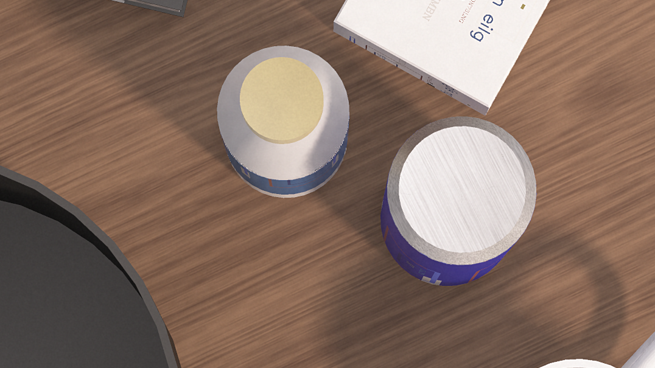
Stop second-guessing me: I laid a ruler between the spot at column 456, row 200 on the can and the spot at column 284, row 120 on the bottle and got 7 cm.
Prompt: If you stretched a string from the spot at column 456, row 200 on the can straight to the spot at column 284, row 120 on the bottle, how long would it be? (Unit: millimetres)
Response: 70

